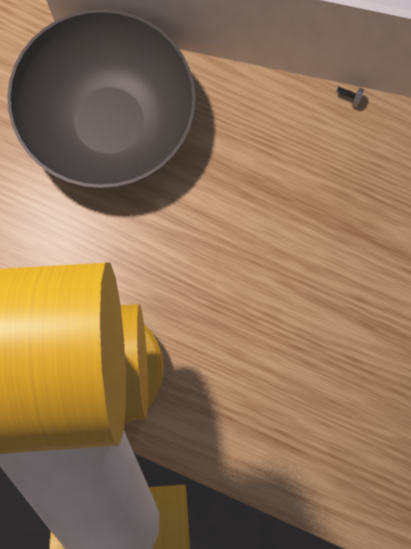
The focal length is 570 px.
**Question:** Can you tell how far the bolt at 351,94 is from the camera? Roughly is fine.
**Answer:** ~62 cm

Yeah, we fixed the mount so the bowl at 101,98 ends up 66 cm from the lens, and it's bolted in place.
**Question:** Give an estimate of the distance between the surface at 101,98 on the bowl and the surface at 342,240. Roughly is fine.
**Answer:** ~31 cm

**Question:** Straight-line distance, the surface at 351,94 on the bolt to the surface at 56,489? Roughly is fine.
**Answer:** ~53 cm

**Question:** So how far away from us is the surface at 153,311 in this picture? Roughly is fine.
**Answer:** ~62 cm

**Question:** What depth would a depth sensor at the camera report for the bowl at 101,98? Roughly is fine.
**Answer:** 66 cm

